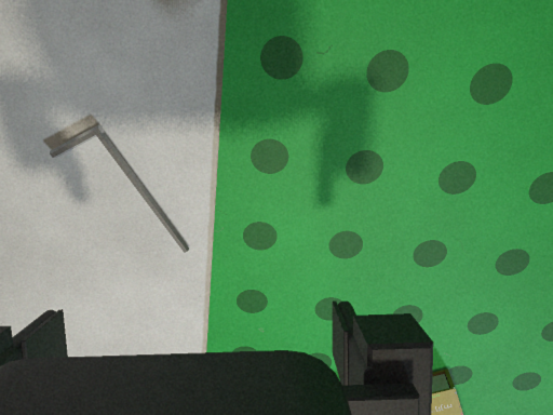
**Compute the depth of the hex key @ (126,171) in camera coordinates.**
179 mm

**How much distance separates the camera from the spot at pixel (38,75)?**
163 mm

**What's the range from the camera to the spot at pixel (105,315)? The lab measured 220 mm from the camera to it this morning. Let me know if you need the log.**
220 mm

